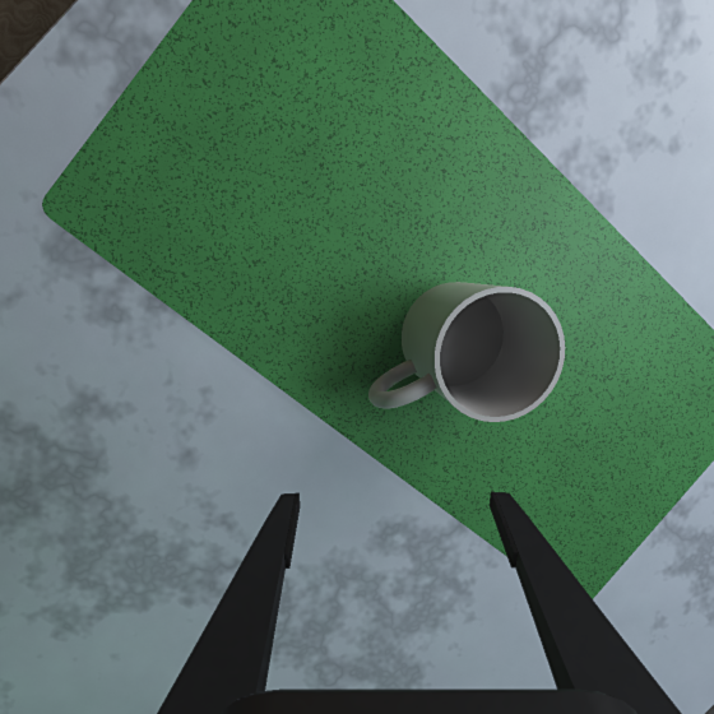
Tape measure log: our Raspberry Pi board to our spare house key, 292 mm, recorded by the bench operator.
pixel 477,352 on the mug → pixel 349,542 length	168 mm
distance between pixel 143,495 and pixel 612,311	357 mm
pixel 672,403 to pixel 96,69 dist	455 mm
